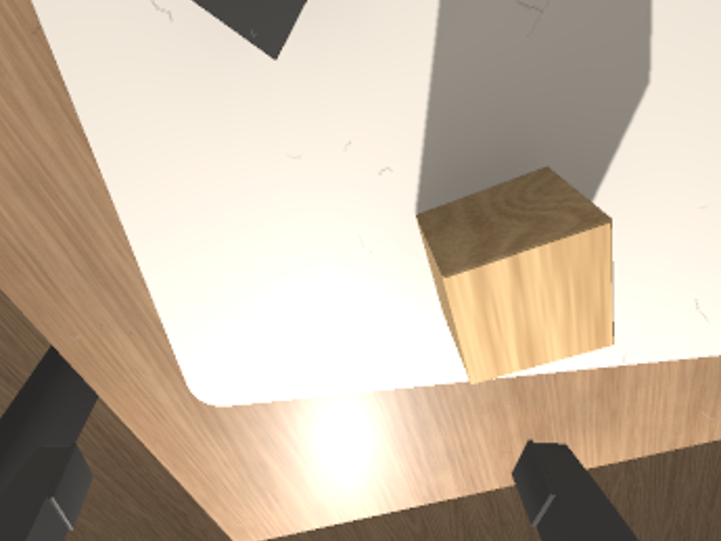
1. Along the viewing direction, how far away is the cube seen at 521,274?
0.128 metres.
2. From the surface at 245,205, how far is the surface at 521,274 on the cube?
0.084 metres.
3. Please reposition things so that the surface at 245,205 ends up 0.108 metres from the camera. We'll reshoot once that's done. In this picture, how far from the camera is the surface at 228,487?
0.222 metres.
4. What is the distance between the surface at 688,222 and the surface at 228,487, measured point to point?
0.216 metres.
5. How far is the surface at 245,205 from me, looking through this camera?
0.154 metres.
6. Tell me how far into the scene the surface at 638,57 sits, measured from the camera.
0.147 metres.
